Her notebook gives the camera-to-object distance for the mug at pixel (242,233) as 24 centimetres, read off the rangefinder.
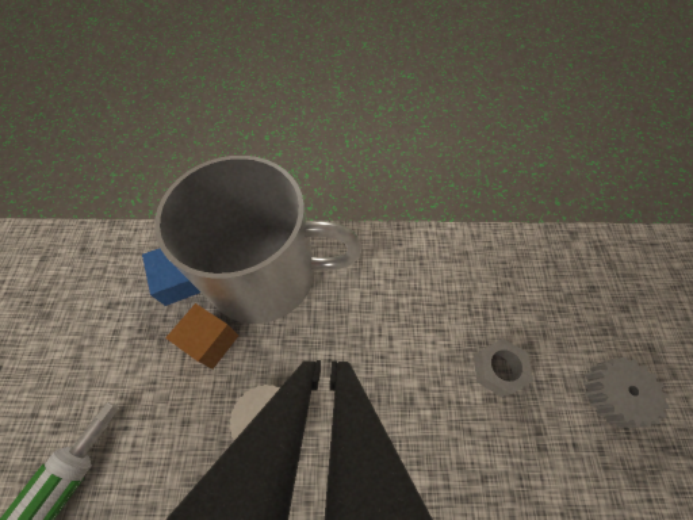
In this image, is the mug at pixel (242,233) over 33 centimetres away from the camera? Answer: No.
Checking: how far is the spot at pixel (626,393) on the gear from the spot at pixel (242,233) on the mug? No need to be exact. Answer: I get 24 centimetres.
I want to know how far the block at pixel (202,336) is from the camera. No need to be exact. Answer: The camera is 19 centimetres from the block at pixel (202,336).
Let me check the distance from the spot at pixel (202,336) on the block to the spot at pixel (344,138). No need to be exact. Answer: I get 100 centimetres.
